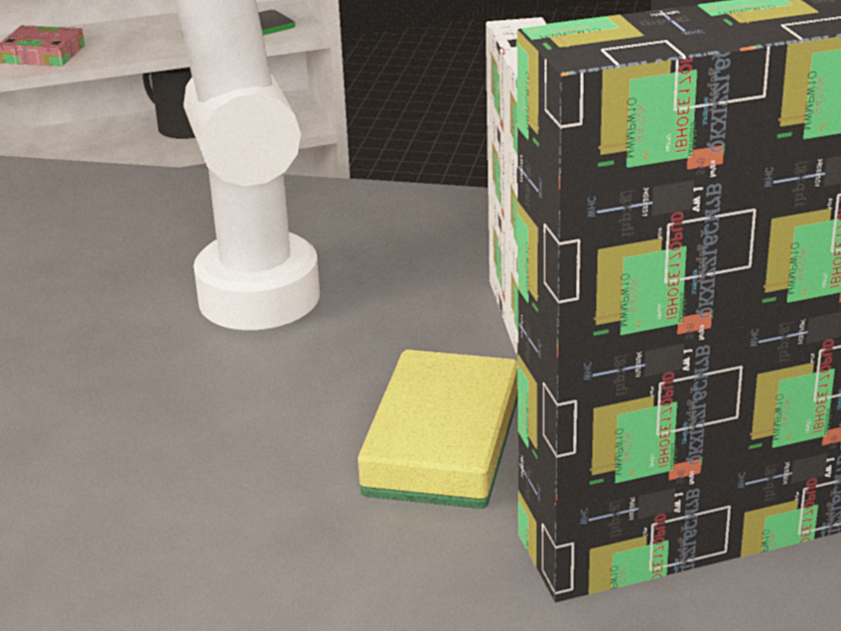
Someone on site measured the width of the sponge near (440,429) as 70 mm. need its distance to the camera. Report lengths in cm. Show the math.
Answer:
Actual size ~ 7.0 cm (from the question)
Edges: (373, 421), (506, 435)
Size in pixels = sqrt((506 - 373)**2 + (435 - 421)**2) = 134 px
Focal length ~ 1480 px
Distance from the camera = focal length * actual size / size in pixels = 1480 * 7.0 / 134 = 77.3 cm
